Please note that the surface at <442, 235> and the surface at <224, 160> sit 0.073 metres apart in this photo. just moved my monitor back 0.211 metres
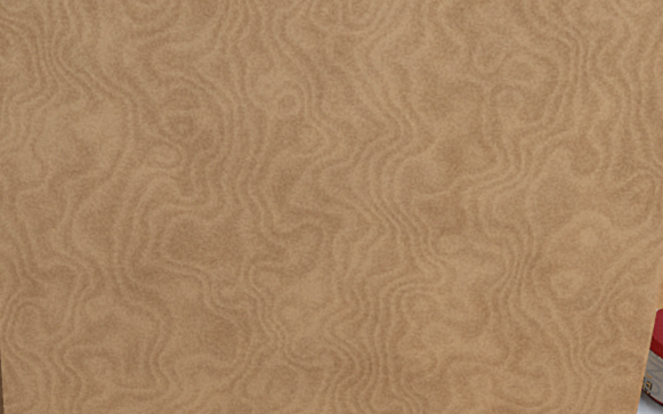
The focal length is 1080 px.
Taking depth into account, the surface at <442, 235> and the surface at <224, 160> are 0.073 metres apart.
